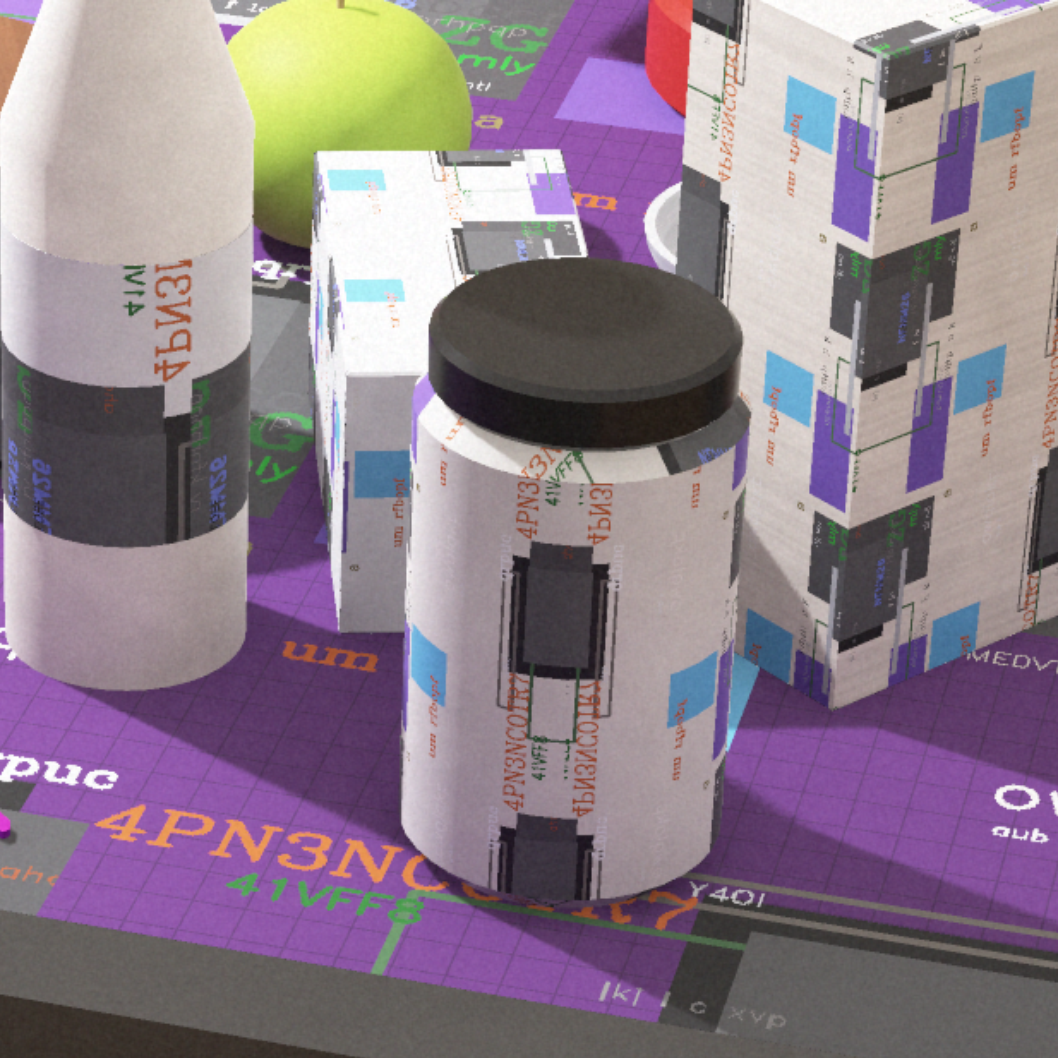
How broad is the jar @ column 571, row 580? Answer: Approx. 0.074 metres.
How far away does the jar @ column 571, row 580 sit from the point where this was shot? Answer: Approx. 1.065 metres.
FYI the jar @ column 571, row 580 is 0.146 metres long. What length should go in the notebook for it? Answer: 0.146 metres.
